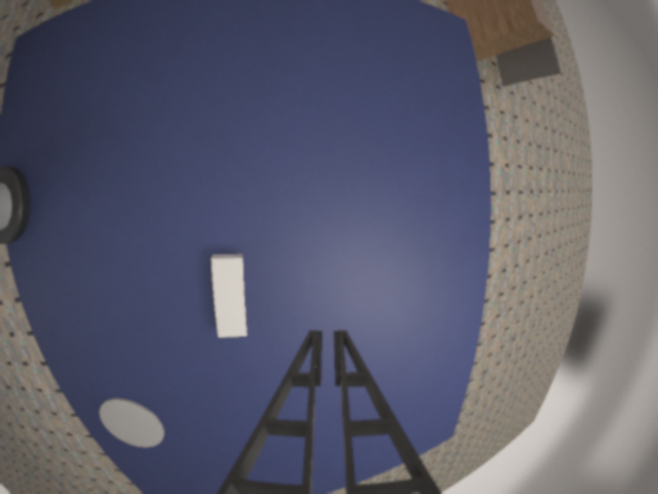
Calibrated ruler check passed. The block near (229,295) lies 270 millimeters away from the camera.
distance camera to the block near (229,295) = 270 millimeters.
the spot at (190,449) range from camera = 305 millimeters.
